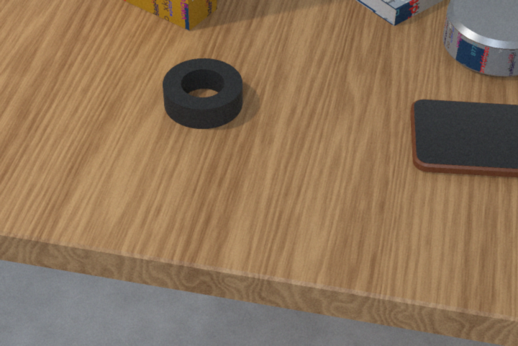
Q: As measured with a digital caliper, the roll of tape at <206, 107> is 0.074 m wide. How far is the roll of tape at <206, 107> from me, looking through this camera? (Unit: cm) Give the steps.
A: True size = 7.4 cm (from the question)
Opposite edges: (163, 93), (242, 93)
Apparent size = 242 - 163 = 79 px
Focal length: about 990 px
Distance = focal length * true size / apparent size = 990 * 7.4 / 79 = 92.7 cm
